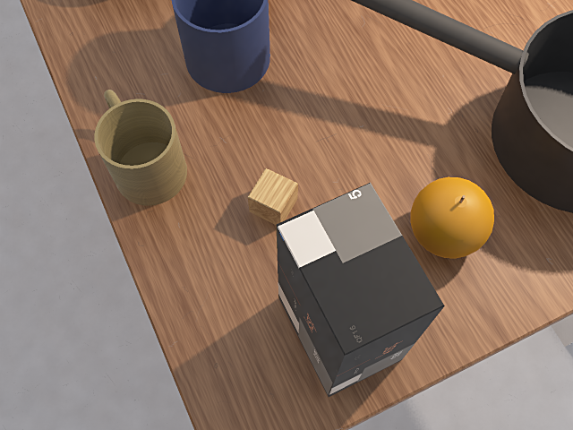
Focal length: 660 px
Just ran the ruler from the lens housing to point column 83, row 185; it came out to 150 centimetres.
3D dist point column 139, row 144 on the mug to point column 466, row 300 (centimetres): 32.6
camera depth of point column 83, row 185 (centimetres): 150
